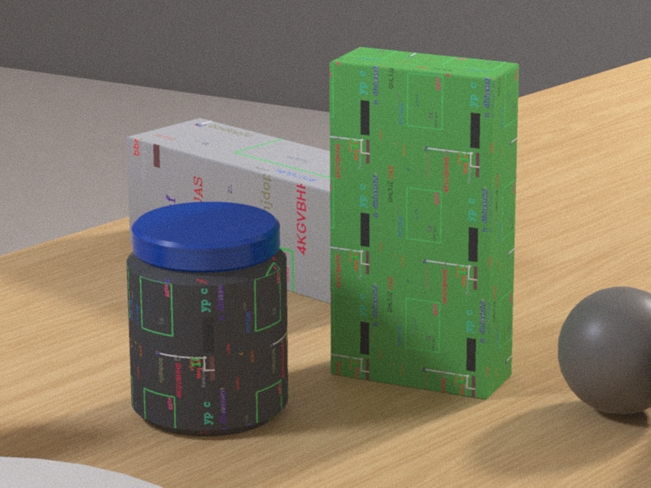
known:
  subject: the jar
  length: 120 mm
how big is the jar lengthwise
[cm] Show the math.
Real size ≈ 12.0 cm (as stated)
So the length is 12.0 cm.
